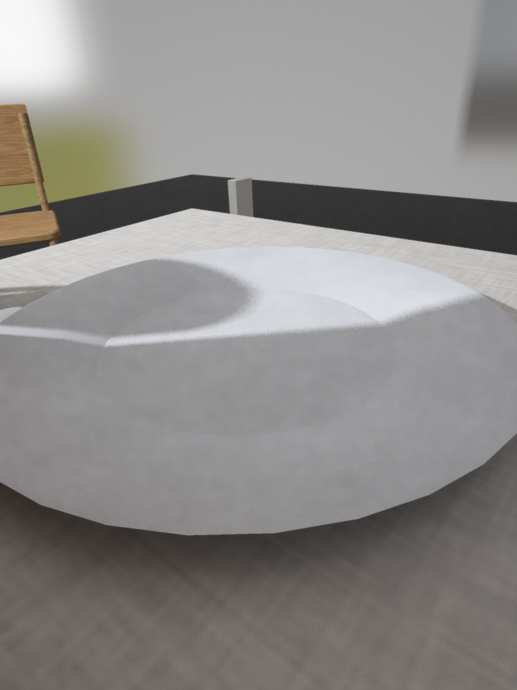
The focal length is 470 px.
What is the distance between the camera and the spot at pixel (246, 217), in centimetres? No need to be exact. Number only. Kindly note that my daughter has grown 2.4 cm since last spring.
49

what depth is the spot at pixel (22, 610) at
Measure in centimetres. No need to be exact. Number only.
12

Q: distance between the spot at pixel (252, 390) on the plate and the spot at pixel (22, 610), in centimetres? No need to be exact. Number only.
11

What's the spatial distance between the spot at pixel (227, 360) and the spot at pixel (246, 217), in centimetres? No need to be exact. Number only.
31

